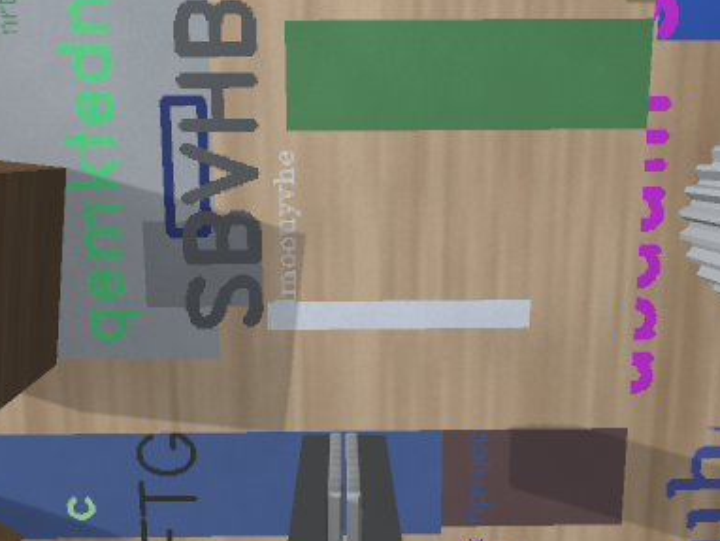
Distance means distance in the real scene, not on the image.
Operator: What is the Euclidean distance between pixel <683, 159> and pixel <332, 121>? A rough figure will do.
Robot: Around 0.08 m.
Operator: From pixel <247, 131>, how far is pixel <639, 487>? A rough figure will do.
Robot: ~0.13 m
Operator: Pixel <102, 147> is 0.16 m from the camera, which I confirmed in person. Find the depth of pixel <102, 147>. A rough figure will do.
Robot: It's 0.16 m, as stated.
